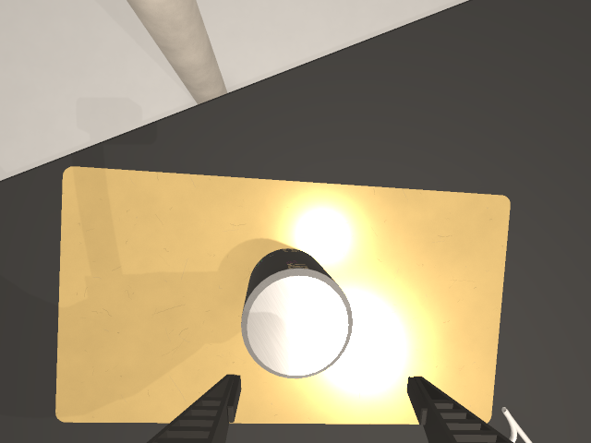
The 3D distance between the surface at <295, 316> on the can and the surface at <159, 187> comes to 0.18 m.
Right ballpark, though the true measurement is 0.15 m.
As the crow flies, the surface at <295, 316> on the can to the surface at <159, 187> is 0.15 m.
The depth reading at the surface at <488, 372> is 0.29 m.
